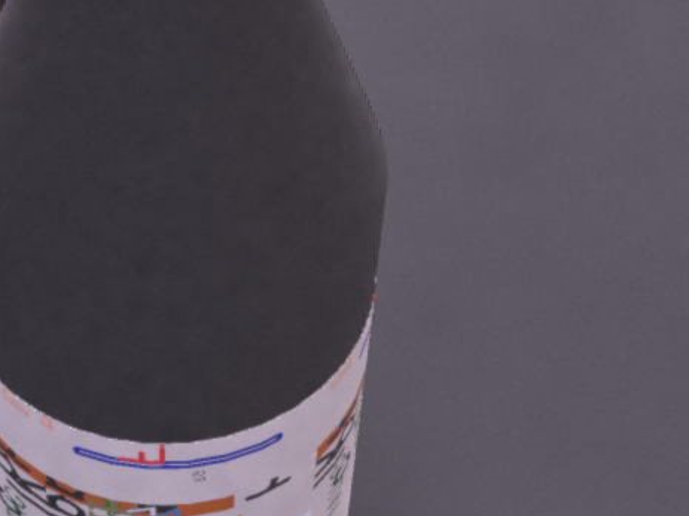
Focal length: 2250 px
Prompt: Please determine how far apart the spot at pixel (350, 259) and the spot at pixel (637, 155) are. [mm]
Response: 207 mm.

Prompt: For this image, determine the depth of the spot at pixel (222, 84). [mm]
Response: 265 mm.

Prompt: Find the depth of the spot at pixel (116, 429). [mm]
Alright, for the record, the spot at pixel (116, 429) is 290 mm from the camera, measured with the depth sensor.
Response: 290 mm.

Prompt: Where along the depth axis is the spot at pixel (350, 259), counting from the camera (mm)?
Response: 283 mm.

